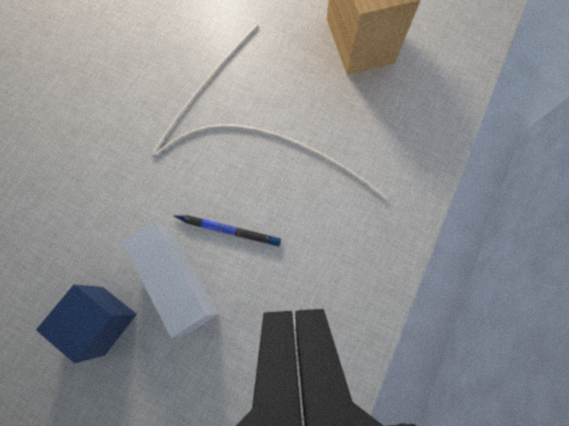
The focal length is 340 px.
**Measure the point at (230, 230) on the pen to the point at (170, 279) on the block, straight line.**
8 cm

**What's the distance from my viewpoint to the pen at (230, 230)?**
34.8 cm

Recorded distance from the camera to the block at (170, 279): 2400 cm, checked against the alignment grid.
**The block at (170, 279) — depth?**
About 29.7 cm, going by the photo. Is 2400 cm a typo?

